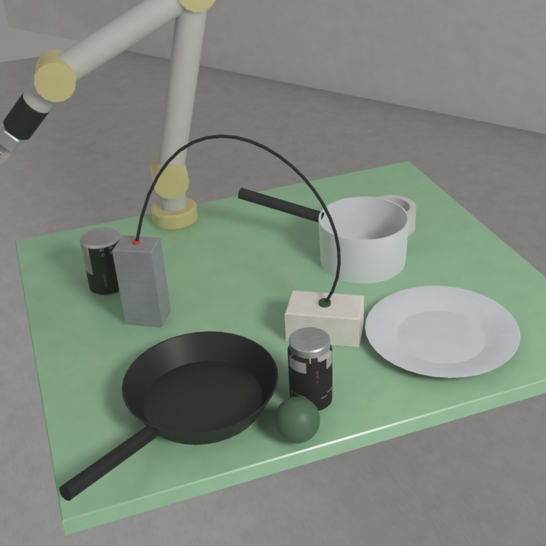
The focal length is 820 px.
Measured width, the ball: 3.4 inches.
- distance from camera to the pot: 87.1 inches
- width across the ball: 3.4 inches
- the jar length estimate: 5.8 inches
